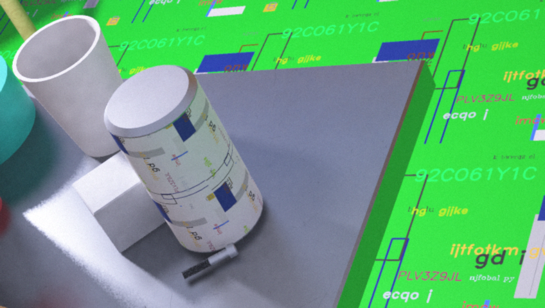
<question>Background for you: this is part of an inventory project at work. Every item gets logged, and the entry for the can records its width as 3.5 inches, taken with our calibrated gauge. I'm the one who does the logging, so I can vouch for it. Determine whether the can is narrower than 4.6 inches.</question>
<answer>yes</answer>
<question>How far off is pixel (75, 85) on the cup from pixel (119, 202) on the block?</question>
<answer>about 5.8 inches</answer>
